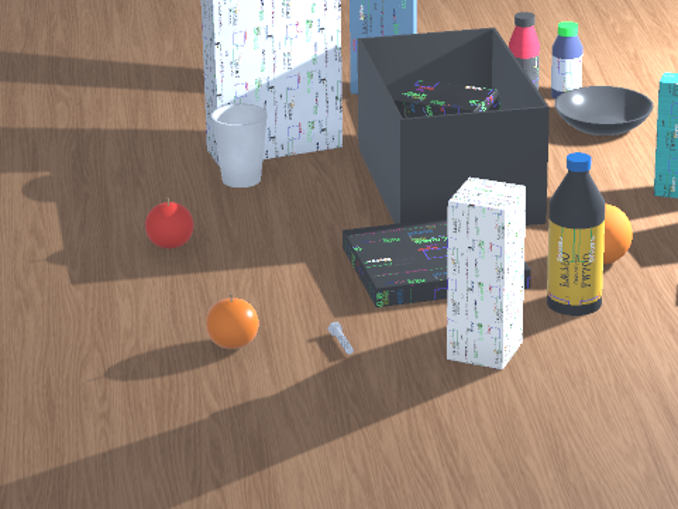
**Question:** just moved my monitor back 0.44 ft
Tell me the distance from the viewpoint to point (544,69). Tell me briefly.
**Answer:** Relative to the camera, point (544,69) sits at a depth of 12.2 ft.

